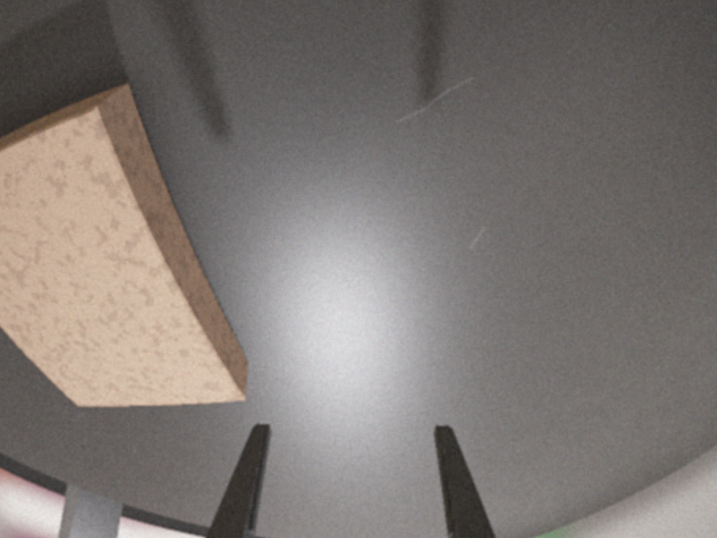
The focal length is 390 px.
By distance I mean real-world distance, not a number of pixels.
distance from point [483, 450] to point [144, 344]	0.277 m
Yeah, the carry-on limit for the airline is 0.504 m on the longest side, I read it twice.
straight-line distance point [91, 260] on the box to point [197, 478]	0.267 m
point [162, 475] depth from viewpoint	0.281 m
